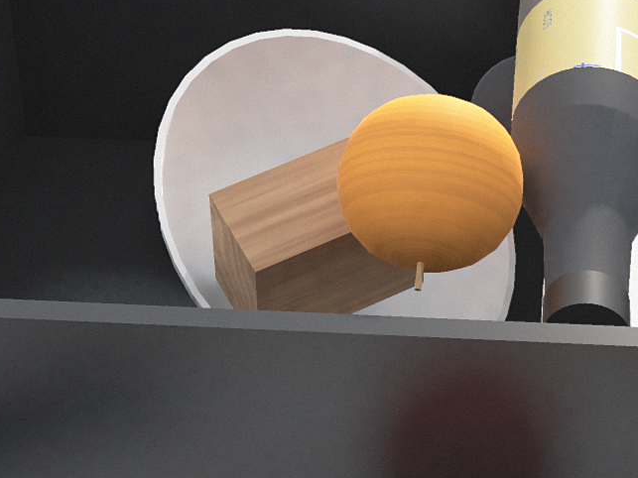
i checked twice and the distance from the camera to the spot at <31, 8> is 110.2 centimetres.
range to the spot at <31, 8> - 110.2 centimetres.
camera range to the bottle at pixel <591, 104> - 87.8 centimetres.
